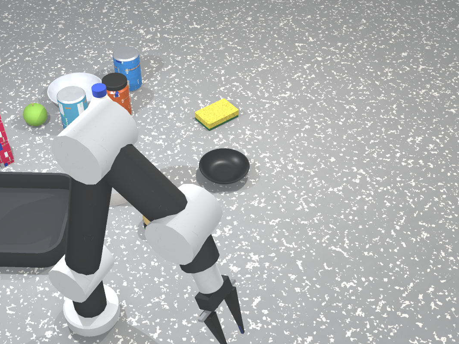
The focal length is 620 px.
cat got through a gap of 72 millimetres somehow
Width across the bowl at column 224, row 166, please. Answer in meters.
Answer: 0.12 m.
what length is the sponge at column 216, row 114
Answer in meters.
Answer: 0.11 m.
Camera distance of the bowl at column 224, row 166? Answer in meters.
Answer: 1.56 m.
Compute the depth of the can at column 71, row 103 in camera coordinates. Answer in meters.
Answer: 1.58 m.
